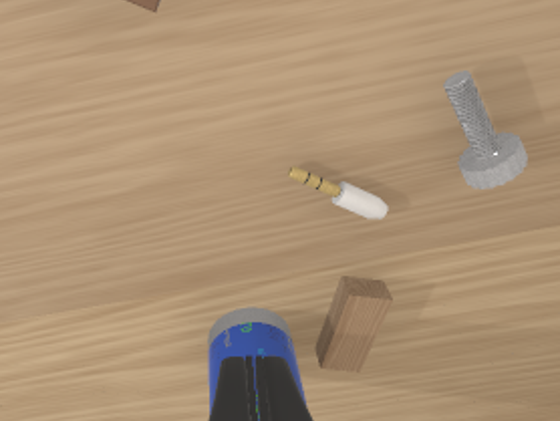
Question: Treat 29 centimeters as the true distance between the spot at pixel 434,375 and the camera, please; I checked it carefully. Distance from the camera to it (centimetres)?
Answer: 29

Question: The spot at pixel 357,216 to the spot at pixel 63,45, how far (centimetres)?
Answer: 13.6

